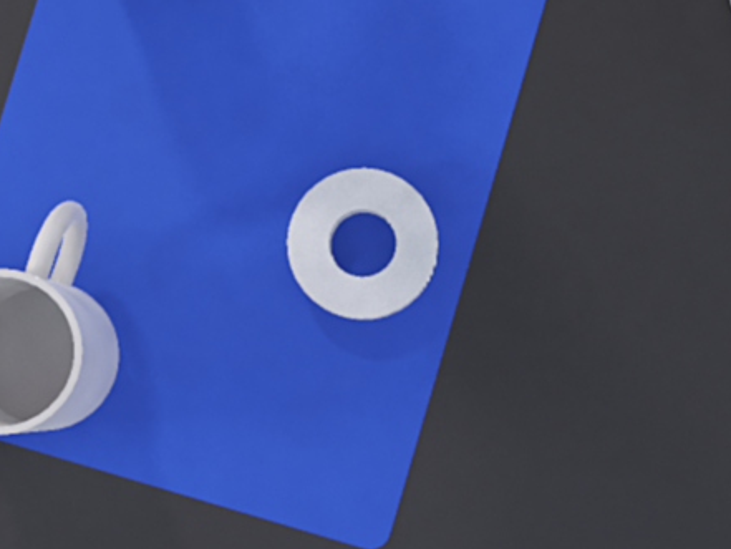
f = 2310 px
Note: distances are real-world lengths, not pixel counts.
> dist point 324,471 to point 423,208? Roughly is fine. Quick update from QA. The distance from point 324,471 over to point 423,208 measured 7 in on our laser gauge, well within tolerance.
7 in.
